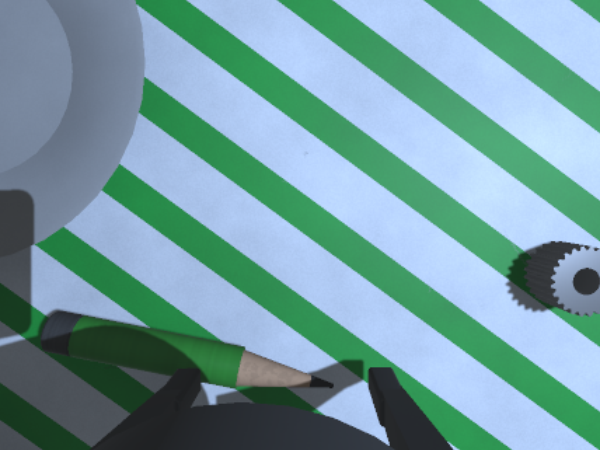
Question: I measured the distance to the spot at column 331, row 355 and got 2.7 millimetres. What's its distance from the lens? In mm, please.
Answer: That 2.7 millimetres doesn't fit this picture. I'd estimate 182 millimetres.

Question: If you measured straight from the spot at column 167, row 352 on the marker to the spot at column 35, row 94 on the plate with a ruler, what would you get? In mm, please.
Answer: About 114 millimetres, straight-line.

